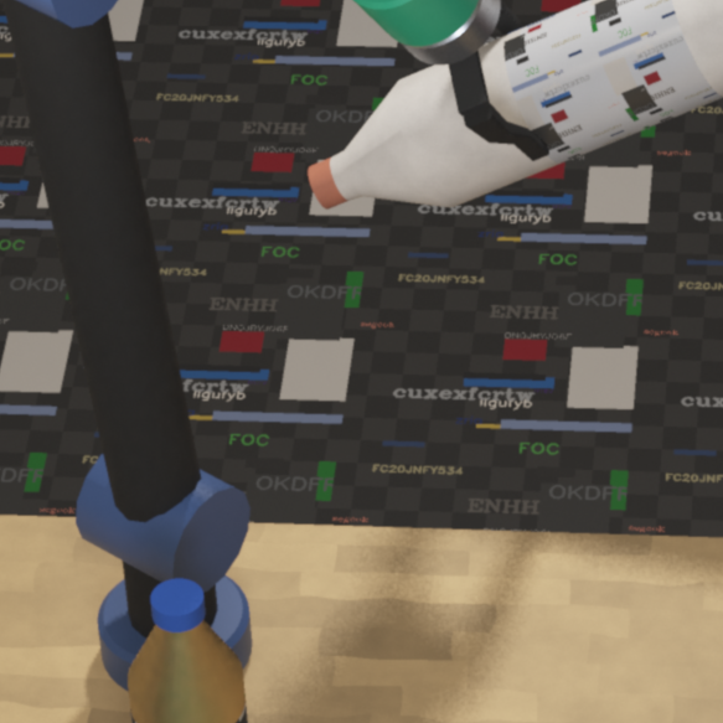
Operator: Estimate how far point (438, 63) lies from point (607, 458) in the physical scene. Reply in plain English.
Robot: They're about 1.16 m apart.
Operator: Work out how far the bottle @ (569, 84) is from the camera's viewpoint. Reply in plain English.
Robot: Maybe 2.9 m.
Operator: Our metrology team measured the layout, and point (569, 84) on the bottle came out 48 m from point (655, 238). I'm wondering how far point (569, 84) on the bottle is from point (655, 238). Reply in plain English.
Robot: That 48 m doesn't fit this picture. I'd estimate 1.28 m.
